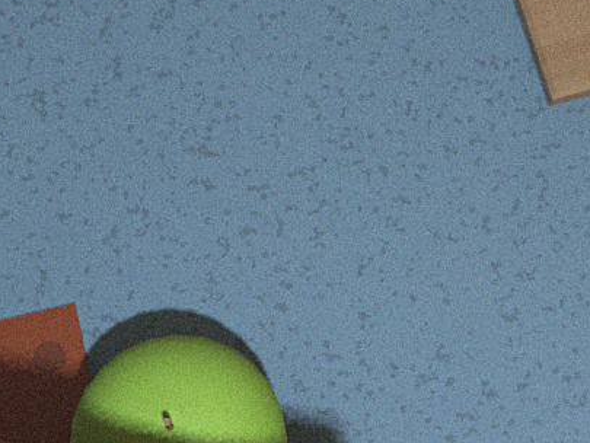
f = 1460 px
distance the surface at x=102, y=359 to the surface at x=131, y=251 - 4.4 centimeters
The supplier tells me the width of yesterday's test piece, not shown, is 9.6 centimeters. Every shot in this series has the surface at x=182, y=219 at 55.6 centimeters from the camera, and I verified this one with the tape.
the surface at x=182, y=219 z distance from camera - 55.6 centimeters
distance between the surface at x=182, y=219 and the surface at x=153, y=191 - 1.6 centimeters
